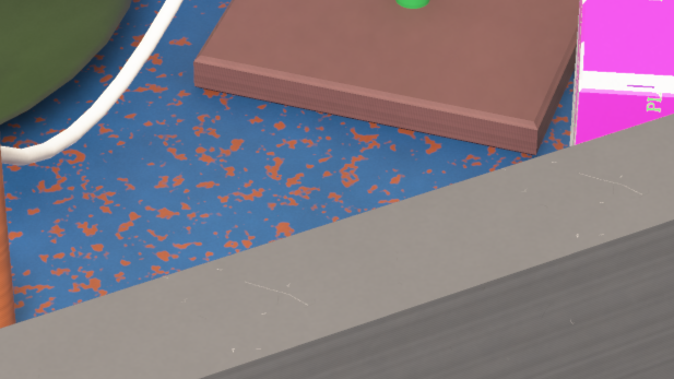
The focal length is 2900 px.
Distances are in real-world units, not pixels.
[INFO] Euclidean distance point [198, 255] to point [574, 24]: 0.18 meters
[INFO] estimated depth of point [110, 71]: 1.07 meters
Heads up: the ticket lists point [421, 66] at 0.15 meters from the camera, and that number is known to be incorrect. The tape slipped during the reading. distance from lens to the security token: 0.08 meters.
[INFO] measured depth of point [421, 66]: 1.05 meters
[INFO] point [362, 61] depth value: 1.05 meters
